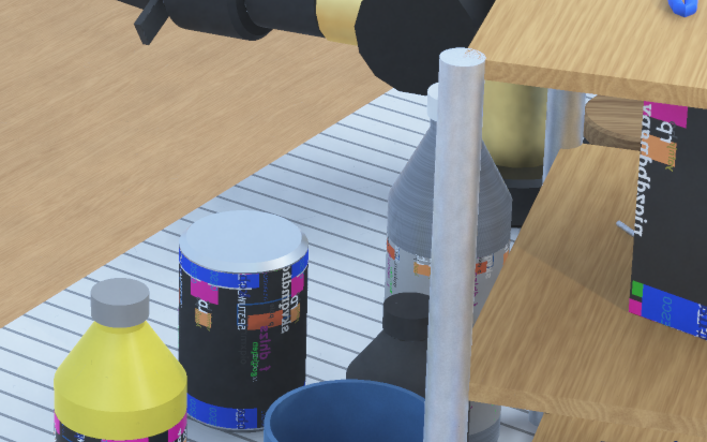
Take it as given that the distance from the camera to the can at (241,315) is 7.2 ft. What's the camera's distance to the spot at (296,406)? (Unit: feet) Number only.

6.7

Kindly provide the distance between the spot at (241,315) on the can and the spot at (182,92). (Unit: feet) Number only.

8.5

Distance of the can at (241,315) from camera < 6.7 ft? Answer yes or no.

No

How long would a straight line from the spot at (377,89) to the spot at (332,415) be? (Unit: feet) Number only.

9

